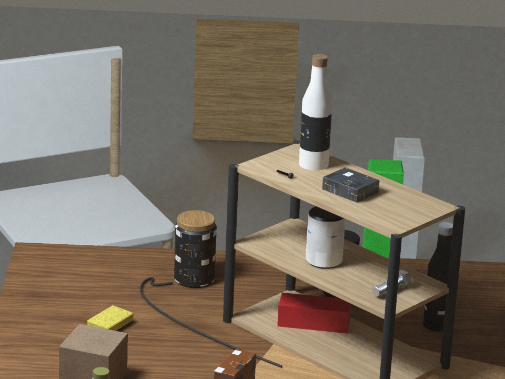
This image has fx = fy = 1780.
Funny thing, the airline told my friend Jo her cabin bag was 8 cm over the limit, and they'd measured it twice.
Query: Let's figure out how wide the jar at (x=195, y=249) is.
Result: about 9 cm
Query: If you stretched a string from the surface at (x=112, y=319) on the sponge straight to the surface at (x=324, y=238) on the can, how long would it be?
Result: about 48 cm
